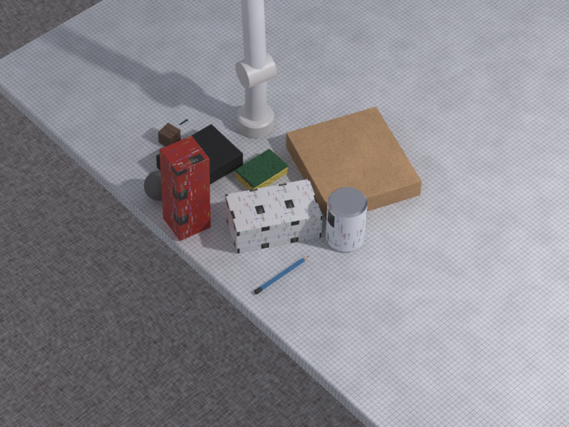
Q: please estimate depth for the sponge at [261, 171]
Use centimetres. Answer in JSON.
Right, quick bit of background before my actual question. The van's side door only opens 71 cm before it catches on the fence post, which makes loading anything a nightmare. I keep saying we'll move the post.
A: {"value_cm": 339}
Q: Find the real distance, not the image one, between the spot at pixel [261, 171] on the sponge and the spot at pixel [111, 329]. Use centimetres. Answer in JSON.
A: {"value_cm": 91}
